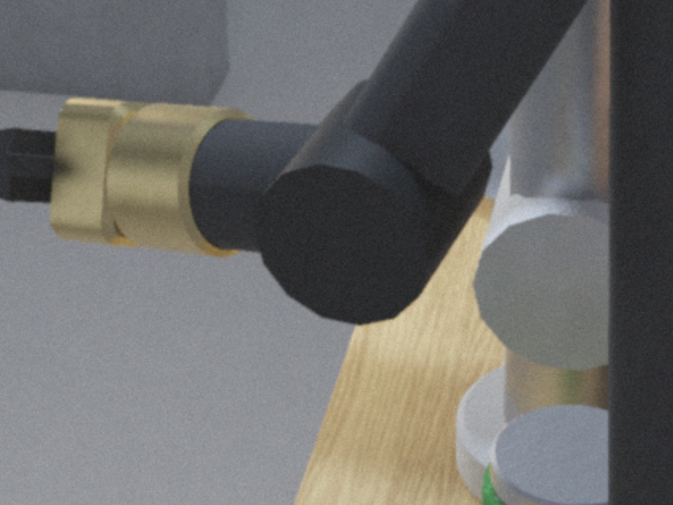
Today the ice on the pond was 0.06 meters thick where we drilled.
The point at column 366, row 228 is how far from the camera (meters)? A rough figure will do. ~0.73 meters
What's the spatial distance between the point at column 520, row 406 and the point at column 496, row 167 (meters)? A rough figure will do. ~0.36 meters
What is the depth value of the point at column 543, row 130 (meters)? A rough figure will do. ~1.05 meters
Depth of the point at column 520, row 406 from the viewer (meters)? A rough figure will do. ~1.16 meters
